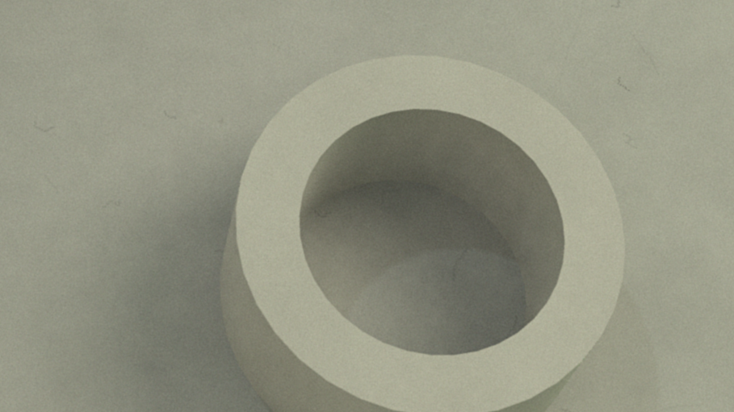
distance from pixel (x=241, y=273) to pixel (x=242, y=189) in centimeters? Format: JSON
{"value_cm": 2.4}
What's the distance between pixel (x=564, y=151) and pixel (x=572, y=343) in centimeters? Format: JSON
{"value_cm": 6}
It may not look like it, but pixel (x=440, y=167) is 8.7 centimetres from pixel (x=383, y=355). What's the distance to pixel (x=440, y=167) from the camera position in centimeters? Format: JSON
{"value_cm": 61.4}
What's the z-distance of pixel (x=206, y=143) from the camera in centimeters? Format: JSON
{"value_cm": 62}
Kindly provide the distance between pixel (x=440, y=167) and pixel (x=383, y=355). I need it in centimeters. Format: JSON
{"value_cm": 8.7}
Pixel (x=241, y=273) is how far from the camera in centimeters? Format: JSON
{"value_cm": 55.5}
